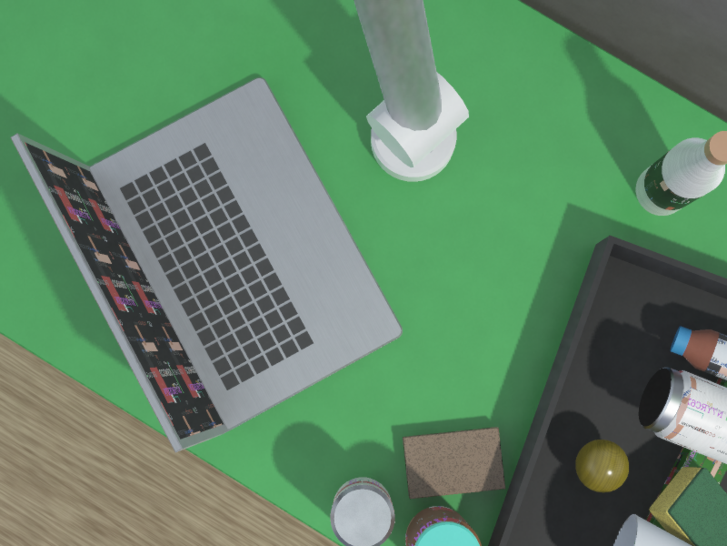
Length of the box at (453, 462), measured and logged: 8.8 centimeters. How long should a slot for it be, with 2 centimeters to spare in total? 10.8 centimeters
